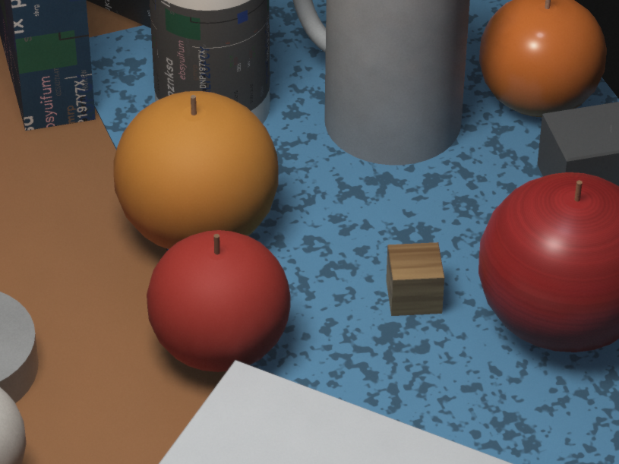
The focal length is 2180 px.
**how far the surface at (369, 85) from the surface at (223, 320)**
approx. 17.2 cm

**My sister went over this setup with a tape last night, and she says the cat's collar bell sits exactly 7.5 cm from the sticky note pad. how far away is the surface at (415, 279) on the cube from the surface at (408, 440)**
approx. 10.1 cm

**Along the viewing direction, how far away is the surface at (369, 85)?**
approx. 106.1 cm

